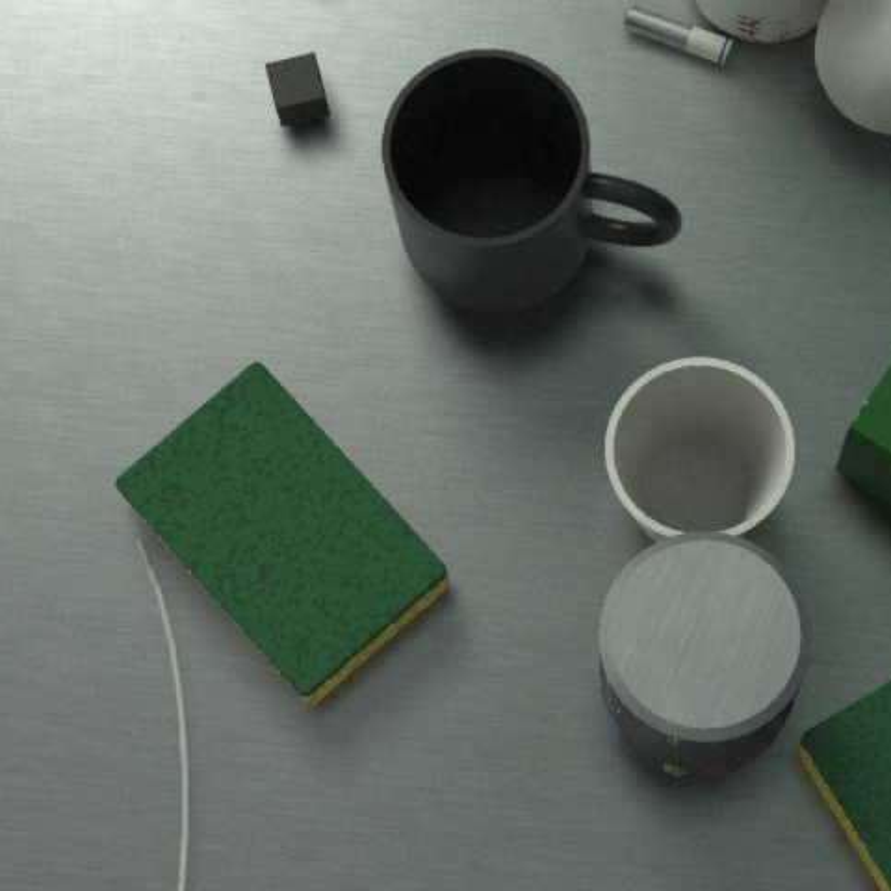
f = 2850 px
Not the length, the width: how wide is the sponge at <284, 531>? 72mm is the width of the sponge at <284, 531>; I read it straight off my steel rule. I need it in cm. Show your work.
True size ≈ 7.2 cm (as stated)
Answer: 7.2 cm
